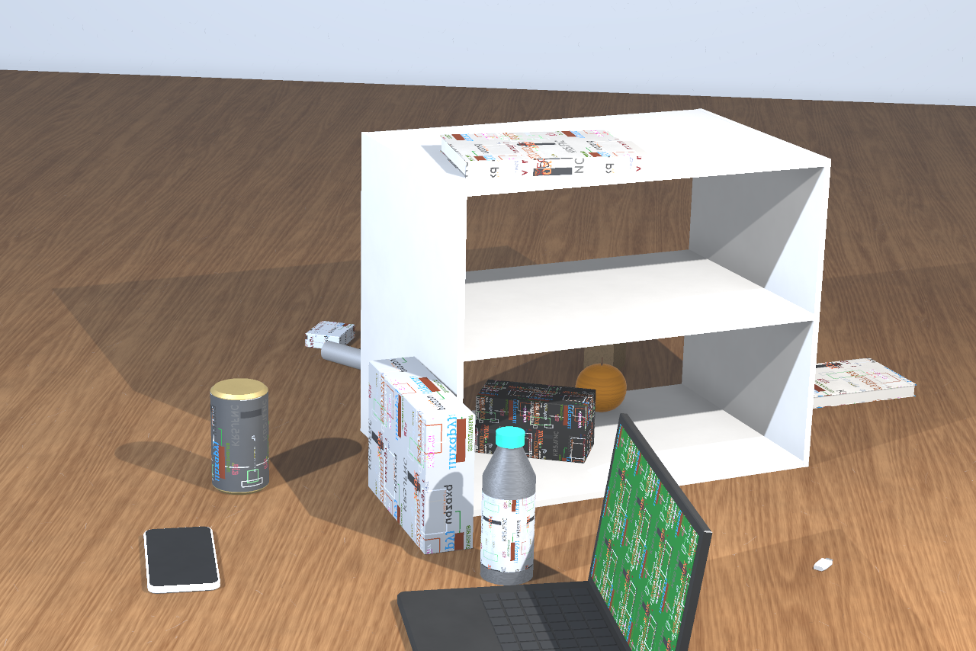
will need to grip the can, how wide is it 0.06 meters
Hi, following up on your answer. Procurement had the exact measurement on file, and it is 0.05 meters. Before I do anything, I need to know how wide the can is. 0.05 meters
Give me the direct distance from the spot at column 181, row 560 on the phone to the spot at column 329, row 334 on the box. 0.59 meters
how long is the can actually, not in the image 0.1 meters
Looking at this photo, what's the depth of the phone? 1.69 meters
